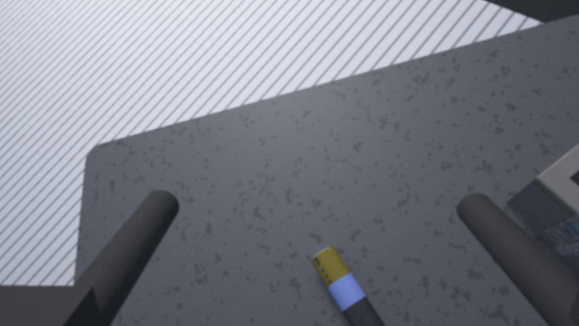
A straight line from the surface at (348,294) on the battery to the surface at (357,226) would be 1.9 inches long.
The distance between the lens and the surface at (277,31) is 13.1 inches.
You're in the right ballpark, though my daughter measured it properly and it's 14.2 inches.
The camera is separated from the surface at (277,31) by 14.2 inches.
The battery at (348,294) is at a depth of 9.2 inches.
